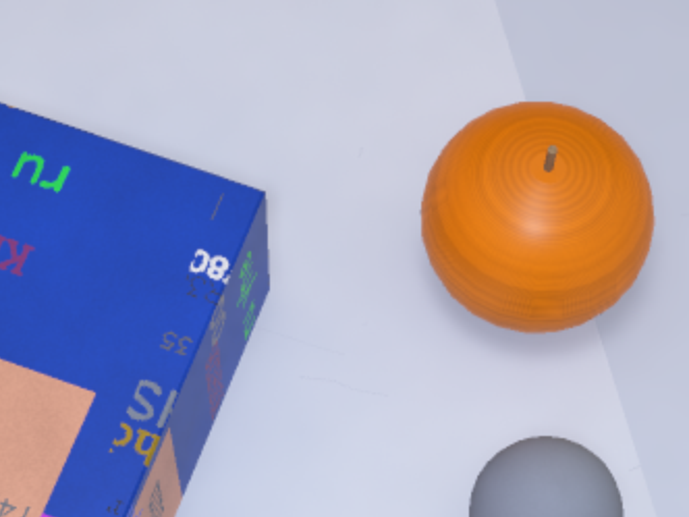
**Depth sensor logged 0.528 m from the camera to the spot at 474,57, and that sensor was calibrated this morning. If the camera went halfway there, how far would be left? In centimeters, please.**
26.4 cm

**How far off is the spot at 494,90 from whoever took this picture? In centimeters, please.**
52.4 cm

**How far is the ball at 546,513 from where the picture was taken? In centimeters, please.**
44.1 cm

